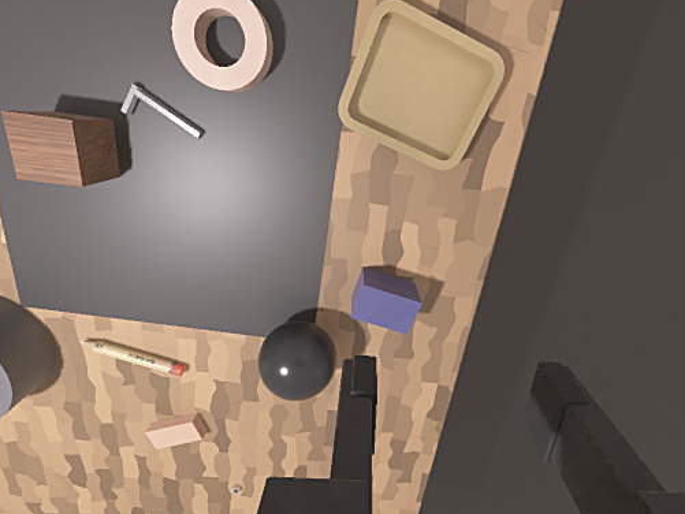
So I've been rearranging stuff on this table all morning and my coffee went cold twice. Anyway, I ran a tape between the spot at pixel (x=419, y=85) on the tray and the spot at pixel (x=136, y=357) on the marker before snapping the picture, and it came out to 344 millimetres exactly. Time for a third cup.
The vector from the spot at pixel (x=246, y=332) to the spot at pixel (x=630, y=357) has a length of 1328 millimetres.
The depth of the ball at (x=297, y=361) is 280 millimetres.
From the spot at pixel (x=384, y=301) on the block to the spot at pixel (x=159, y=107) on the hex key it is 220 millimetres.
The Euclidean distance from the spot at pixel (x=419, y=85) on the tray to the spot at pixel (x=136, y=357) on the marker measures 344 millimetres.
